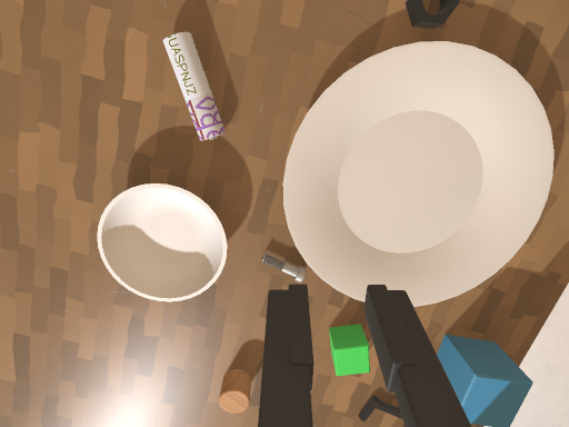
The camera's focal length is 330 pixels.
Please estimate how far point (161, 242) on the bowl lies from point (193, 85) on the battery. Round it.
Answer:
12 centimetres.
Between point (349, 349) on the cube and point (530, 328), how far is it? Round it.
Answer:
17 centimetres.
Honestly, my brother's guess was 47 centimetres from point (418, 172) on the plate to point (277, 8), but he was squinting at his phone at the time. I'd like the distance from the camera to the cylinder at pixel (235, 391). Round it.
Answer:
28 centimetres.
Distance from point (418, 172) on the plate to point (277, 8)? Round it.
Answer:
15 centimetres.
